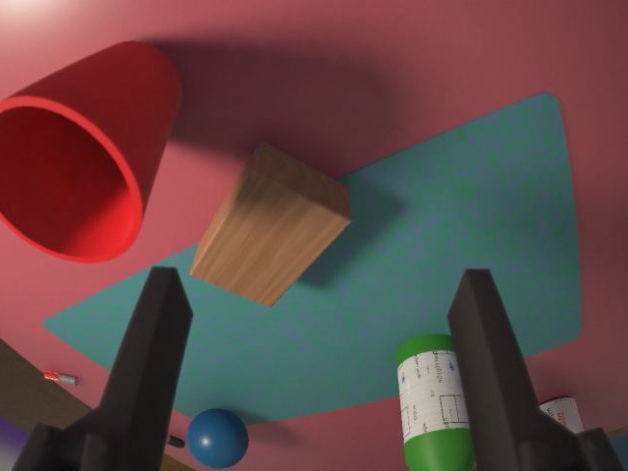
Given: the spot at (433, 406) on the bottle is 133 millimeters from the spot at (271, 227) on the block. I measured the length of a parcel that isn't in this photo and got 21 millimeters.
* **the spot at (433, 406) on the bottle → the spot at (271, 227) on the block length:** 133 millimeters.
